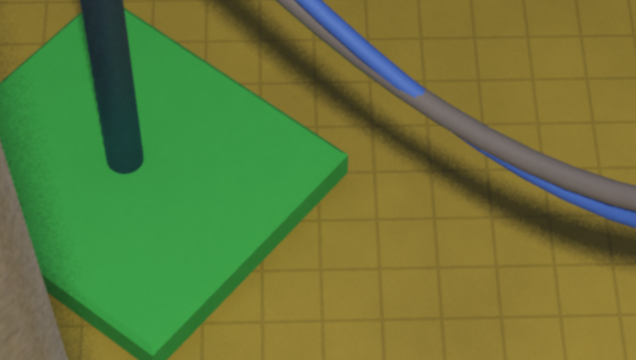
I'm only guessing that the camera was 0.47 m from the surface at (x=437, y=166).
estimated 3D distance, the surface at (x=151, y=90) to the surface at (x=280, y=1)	0.167 m
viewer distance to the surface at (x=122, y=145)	0.58 m
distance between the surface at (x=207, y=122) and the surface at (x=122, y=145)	0.038 m
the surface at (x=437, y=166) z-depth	0.614 m
